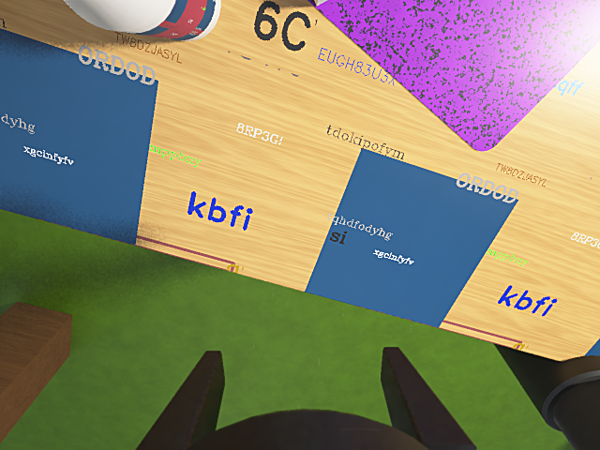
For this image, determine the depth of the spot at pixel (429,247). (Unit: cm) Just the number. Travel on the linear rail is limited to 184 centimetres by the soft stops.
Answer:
29.9
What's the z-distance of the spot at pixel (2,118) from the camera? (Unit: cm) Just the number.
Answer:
25.7
